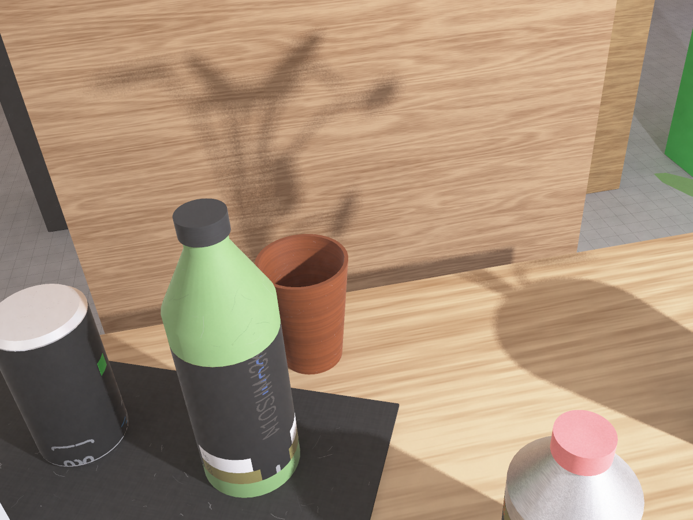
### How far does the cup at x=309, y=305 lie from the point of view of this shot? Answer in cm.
roughly 52.7 cm

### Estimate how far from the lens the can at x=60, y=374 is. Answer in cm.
roughly 46.4 cm

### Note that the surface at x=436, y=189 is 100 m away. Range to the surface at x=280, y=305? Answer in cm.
roughly 53.2 cm

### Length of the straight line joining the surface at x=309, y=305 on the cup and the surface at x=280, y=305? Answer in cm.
roughly 2.2 cm

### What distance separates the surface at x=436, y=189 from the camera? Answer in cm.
I think there's been a mix-up: it looks like 101.8 cm, not 100 m.

